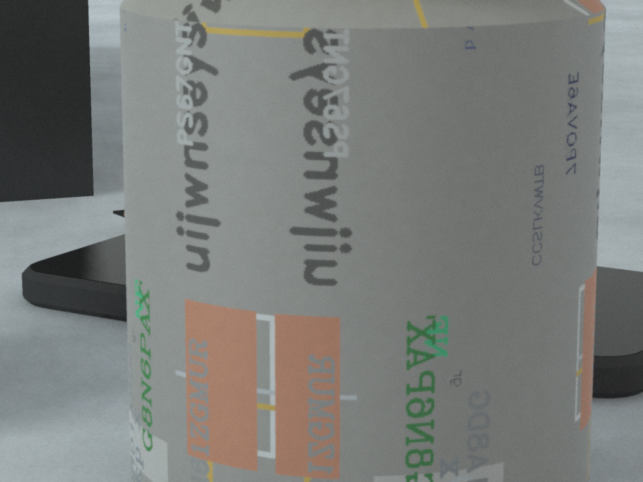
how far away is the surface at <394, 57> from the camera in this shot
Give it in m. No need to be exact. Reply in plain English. The z-distance from the camera to the surface at <394, 57> is 0.24 metres.
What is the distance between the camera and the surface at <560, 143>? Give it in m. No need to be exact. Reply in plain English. The surface at <560, 143> has a depth from the camera of 0.25 metres.
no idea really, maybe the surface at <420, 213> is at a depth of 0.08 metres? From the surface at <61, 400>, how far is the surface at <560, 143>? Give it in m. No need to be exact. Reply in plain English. Taking depth into account, the surface at <61, 400> and the surface at <560, 143> are 0.13 metres apart.
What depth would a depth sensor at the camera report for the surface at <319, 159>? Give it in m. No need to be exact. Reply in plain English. The distance from the camera to the surface at <319, 159> is 0.24 metres.
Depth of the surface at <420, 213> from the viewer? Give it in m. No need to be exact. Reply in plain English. The surface at <420, 213> is at a depth of 0.24 metres.
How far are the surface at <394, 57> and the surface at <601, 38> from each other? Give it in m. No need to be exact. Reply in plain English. Between the surface at <394, 57> and the surface at <601, 38>, the distance is 0.04 metres.
